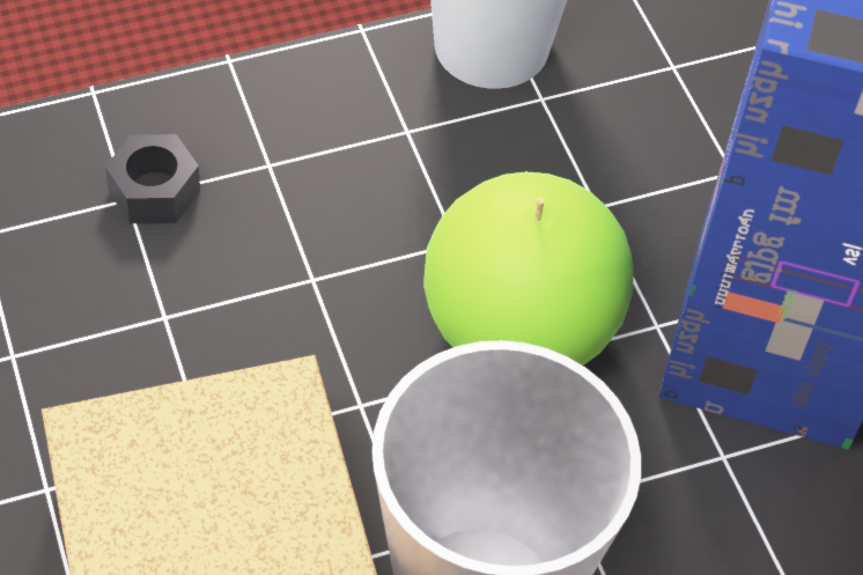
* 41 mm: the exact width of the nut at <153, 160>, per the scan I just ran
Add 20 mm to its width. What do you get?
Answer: 61 mm
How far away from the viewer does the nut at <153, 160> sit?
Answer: 842 mm
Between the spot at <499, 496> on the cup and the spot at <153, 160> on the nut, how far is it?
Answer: 235 mm
